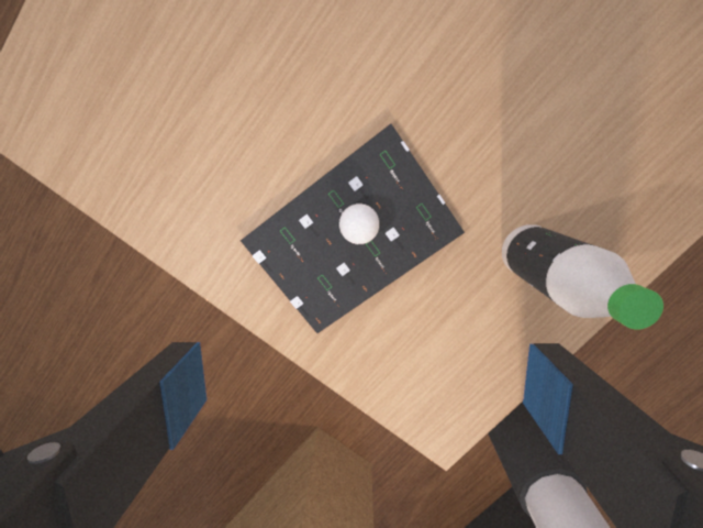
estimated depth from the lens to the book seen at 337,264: 17.3 inches.
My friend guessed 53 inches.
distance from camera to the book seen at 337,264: 17.3 inches.
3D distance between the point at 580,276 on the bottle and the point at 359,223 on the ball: 7.9 inches.
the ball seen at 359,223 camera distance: 15.1 inches.
